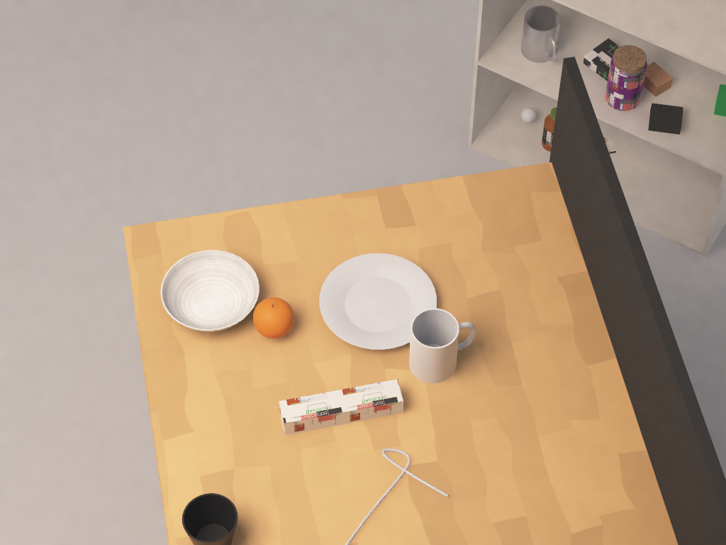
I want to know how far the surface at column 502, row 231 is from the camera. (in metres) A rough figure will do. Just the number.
3.2
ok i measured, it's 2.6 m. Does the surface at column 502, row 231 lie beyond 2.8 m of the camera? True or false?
false
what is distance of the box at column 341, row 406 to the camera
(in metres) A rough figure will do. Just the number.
2.4
